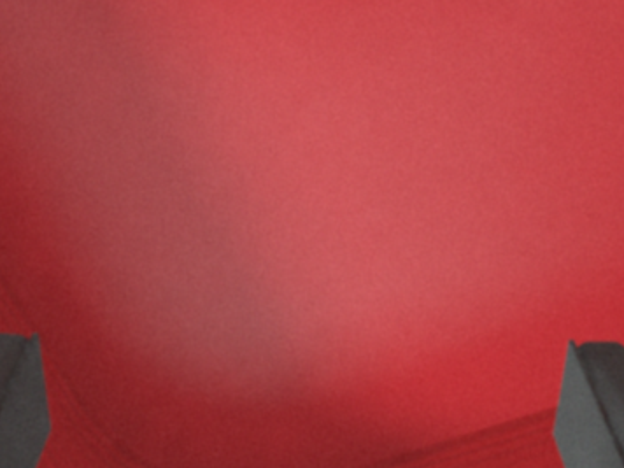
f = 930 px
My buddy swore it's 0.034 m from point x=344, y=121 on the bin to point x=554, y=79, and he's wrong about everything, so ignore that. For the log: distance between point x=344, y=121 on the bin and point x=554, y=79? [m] 0.045 m
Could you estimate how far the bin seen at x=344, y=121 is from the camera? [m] 0.199 m
